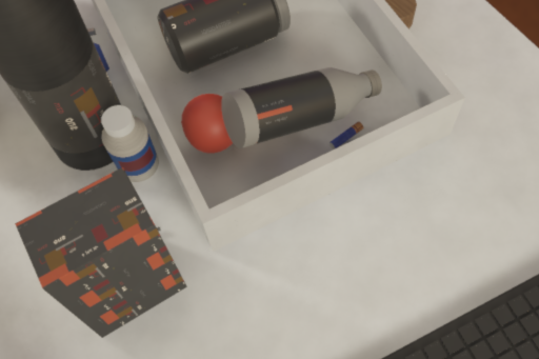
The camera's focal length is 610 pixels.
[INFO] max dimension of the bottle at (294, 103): 18 centimetres
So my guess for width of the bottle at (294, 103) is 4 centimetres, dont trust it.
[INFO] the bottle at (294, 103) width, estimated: 6 centimetres
